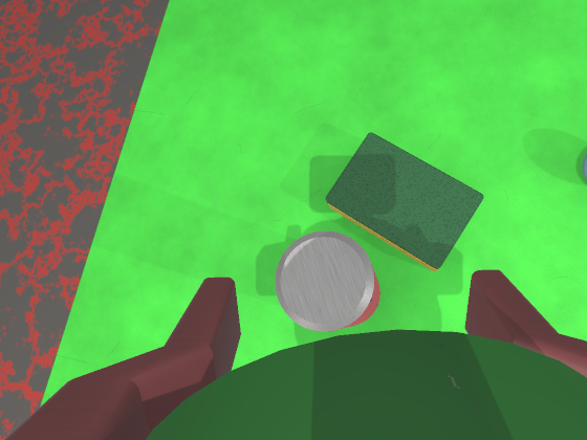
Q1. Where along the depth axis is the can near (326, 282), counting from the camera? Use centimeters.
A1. 22.5cm

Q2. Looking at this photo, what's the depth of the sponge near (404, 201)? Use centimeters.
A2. 33.4cm

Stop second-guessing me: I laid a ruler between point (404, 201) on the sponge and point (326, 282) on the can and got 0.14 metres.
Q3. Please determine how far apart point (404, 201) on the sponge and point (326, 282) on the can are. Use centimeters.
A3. 14cm

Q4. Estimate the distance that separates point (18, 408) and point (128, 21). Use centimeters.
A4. 124.3cm

